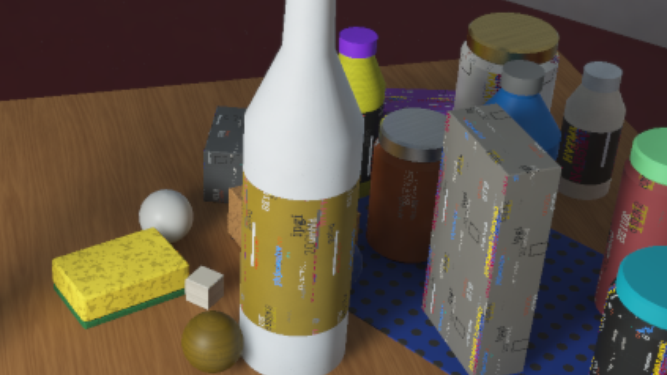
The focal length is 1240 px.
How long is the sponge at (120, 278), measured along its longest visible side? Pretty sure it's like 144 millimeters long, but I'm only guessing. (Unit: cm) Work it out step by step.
Distance ≈ 91.1 cm
Endpoints: (60, 297), (180, 257)
Apparent span = √((180 - 60)² + (297 - 257)²) = 126 px
Actual span = distance · apparent span / focal length = 91.1 · 126 / 1240 = 9.3 cm
